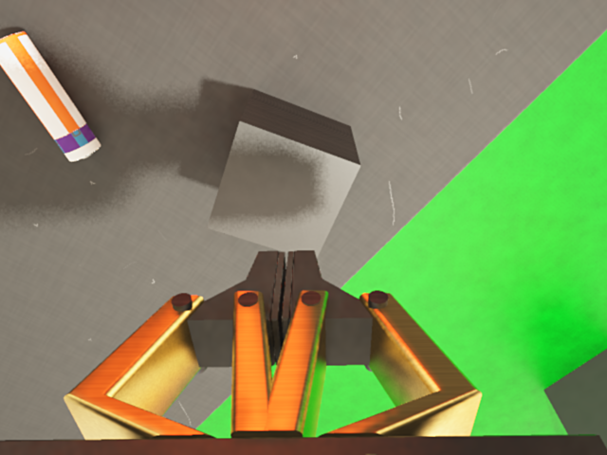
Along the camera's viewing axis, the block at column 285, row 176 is 16 cm out.
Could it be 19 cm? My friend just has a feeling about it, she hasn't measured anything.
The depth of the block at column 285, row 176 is 16 cm.
